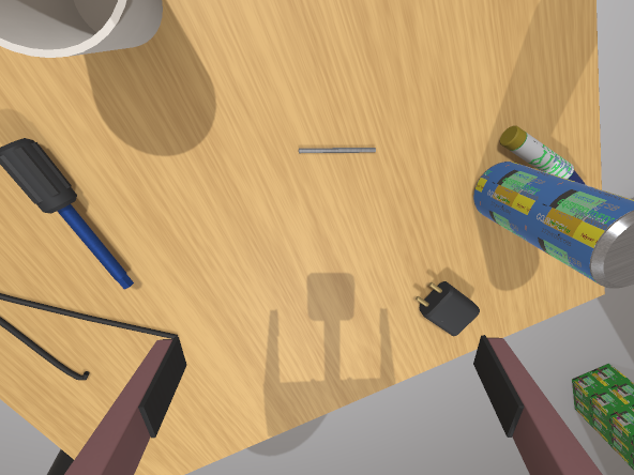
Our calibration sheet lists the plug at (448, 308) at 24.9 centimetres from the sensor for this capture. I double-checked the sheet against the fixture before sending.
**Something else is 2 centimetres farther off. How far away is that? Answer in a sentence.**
That would be 26.9 centimetres.

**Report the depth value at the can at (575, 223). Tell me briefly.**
15.7 centimetres from the camera.

